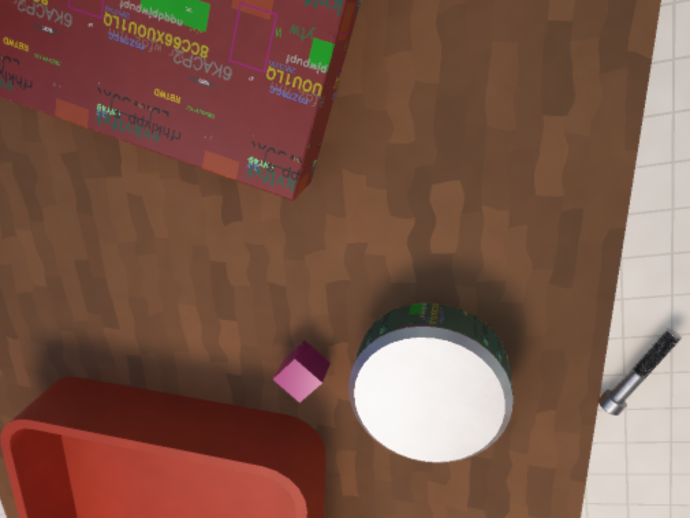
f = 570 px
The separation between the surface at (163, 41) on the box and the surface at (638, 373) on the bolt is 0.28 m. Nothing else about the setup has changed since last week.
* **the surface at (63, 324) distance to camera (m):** 0.37
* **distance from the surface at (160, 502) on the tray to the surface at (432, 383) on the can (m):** 0.25
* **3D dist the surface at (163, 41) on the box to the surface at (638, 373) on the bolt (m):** 0.28
